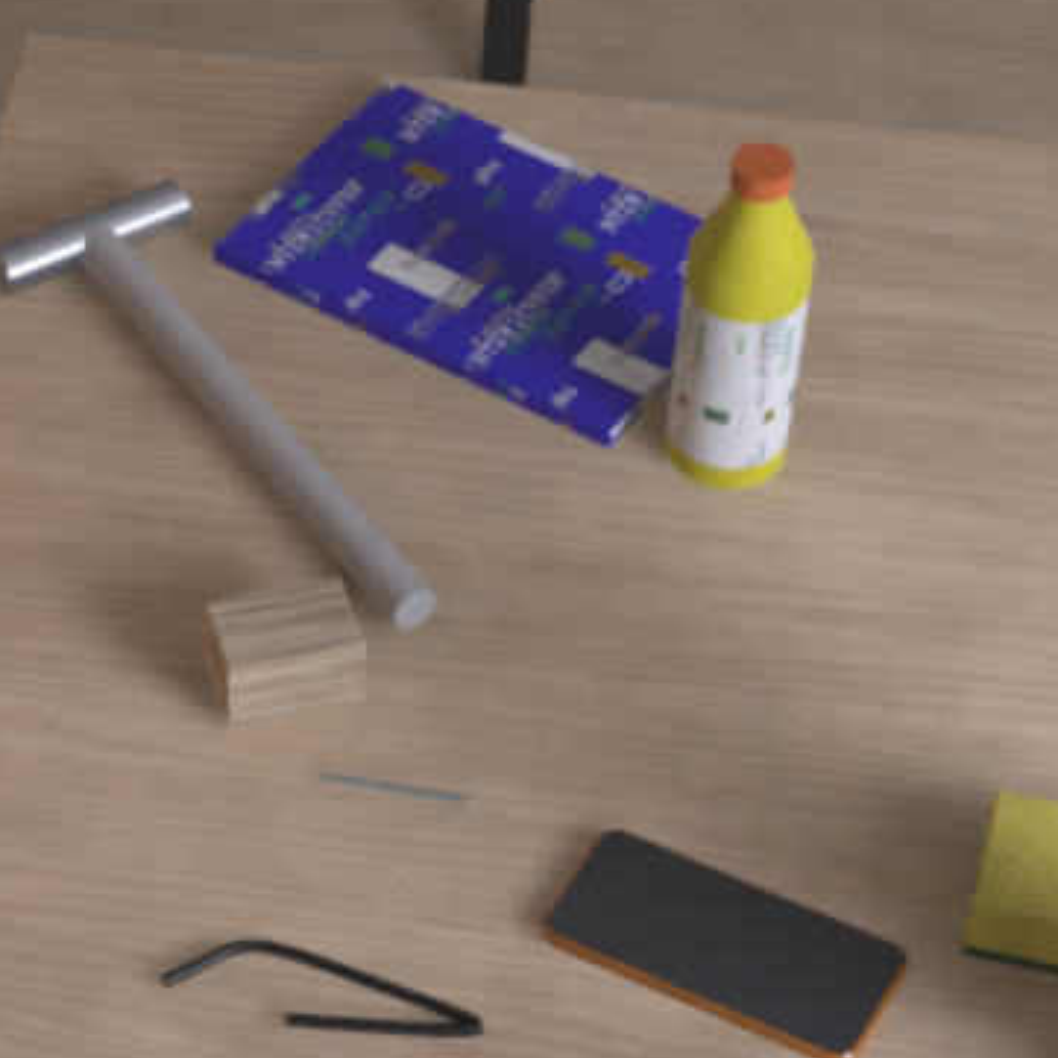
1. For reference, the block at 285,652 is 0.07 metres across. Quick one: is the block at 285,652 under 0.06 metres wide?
No.
